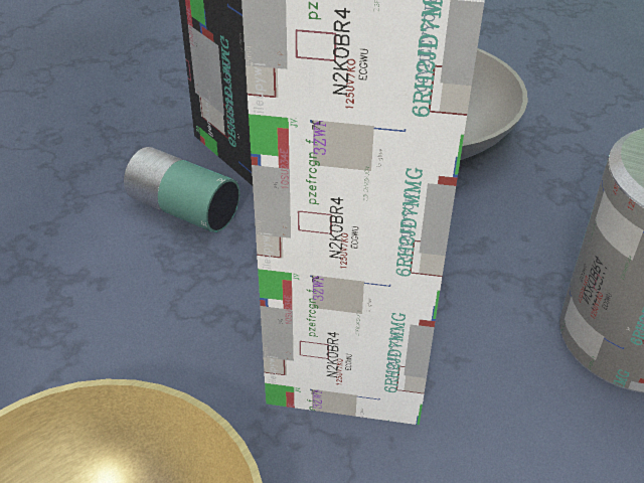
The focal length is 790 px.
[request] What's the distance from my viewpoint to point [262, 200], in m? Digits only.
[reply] 0.291
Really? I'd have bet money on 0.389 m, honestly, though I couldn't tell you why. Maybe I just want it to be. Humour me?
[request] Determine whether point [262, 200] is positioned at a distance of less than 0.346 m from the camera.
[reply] yep
